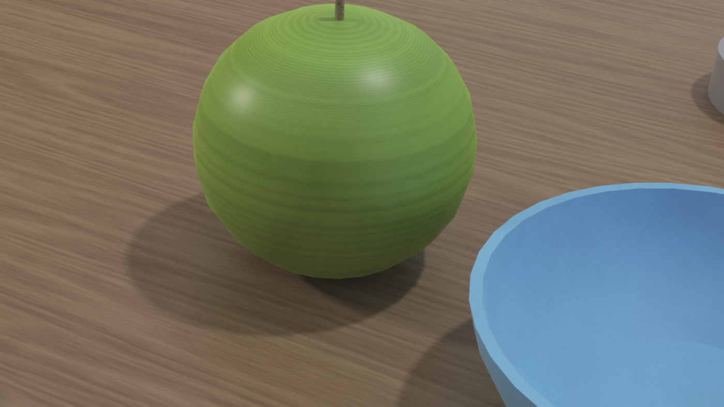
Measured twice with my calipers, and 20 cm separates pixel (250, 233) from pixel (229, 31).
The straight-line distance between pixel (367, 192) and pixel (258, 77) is 4.2 cm.
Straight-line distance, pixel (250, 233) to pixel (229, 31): 20 cm.
